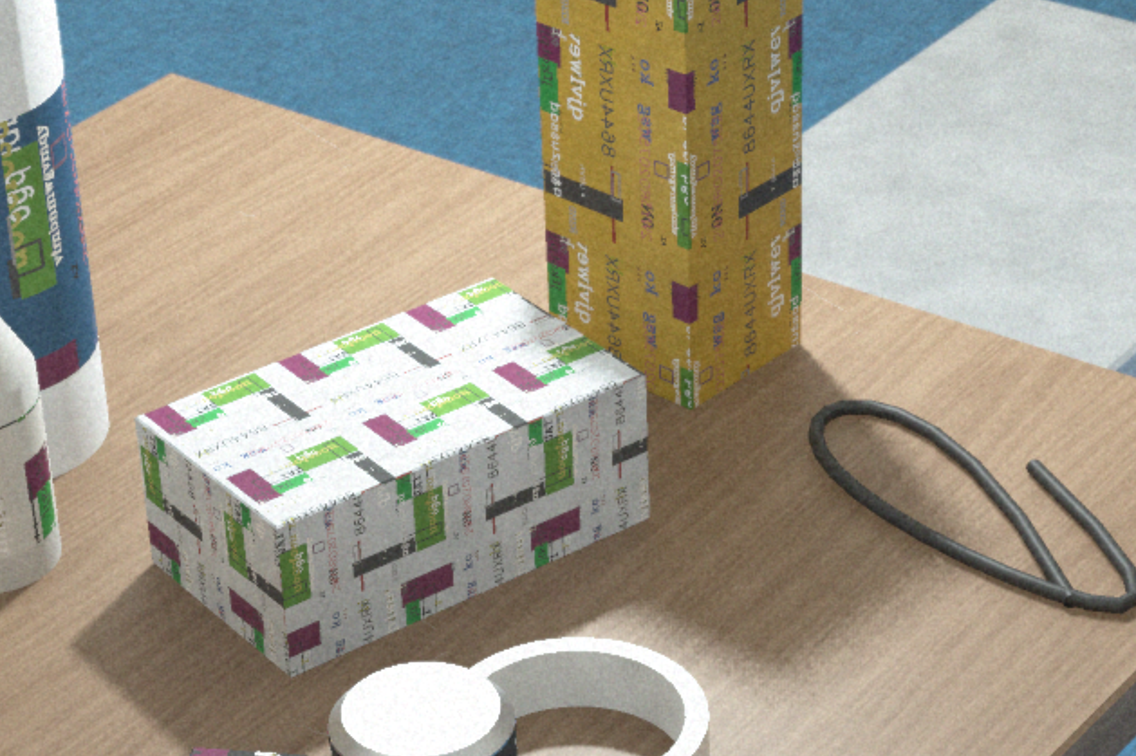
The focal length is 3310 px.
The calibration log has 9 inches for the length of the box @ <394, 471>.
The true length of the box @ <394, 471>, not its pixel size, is 9 inches.
